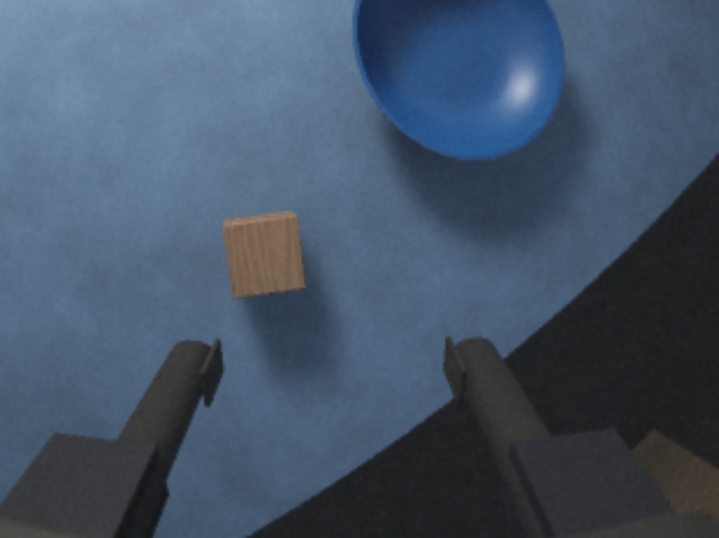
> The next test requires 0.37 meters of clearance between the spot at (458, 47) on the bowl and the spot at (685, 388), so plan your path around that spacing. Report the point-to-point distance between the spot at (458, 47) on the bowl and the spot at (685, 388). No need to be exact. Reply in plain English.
My estimate is 2.07 meters.
